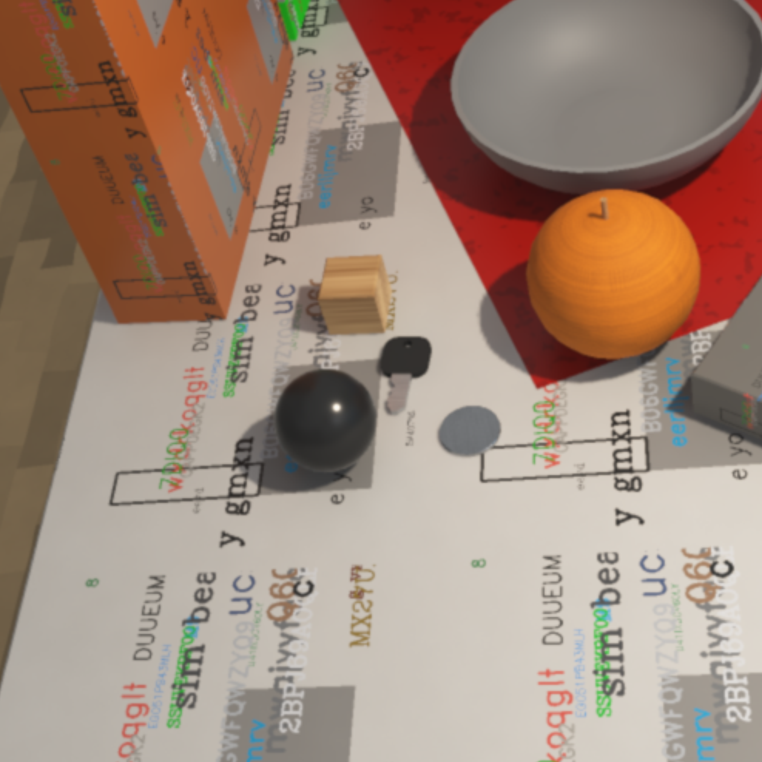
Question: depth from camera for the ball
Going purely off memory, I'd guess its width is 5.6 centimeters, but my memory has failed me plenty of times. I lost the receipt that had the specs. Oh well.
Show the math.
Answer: Actual size ~ 4.1 cm
Endpoints: (273, 420), (375, 420)
Size in the image = 375 - 273 = 102 px
Focal length ~ 1470 px
Distance = focal length * actual size / size in the image = 1470 * 4.1 / 102 = 59.1 cm
